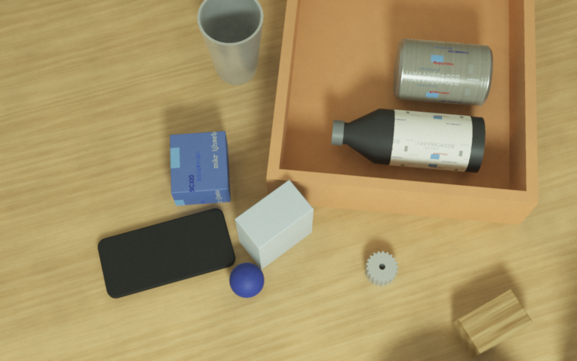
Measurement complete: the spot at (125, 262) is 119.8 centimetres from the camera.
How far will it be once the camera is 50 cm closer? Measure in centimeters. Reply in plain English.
That comes to 69.8 cm.
